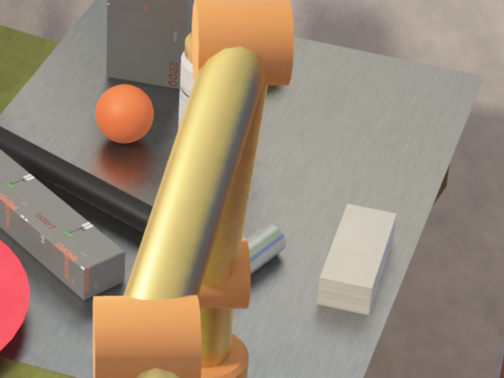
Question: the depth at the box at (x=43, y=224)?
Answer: 1.5 m

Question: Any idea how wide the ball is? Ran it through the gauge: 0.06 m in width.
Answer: 0.06 m

